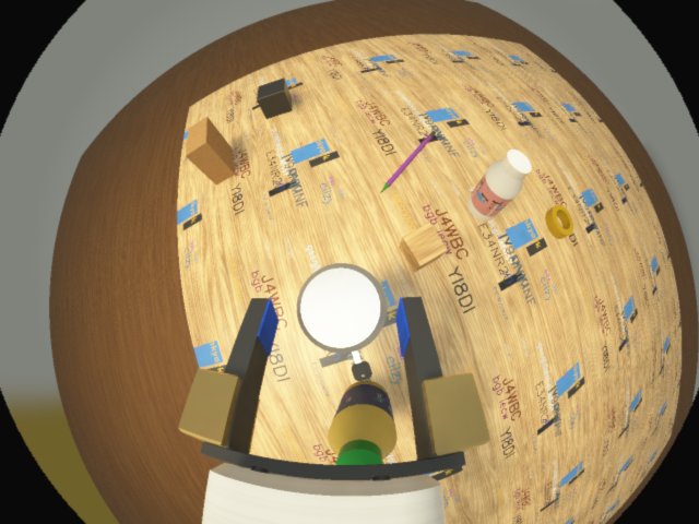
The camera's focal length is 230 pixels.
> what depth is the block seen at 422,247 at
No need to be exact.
9 inches
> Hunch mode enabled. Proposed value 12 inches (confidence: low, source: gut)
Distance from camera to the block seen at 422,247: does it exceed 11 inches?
nope
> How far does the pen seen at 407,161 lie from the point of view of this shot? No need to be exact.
11 inches
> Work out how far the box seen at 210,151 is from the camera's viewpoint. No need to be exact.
10 inches
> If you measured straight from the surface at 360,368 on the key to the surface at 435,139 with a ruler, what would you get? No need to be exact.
13 inches
